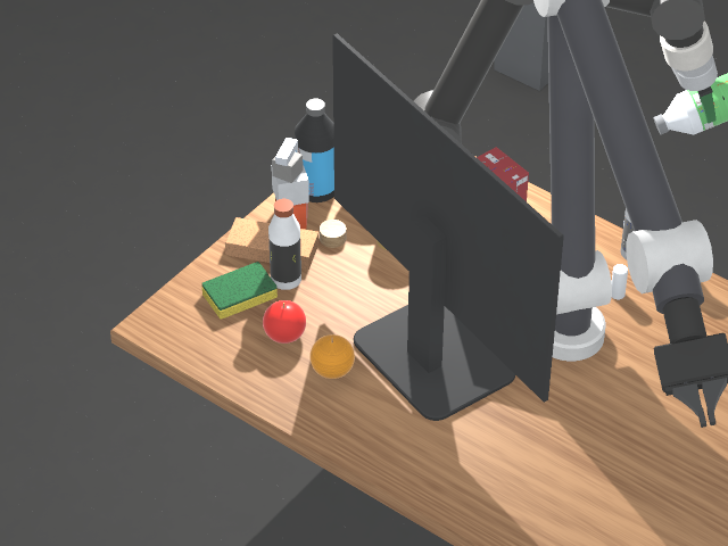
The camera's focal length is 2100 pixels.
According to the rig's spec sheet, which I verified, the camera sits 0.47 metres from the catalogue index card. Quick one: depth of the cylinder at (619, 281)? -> ~3.27 metres
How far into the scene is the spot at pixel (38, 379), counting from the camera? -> ~4.15 metres
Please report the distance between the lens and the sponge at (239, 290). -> ~3.27 metres
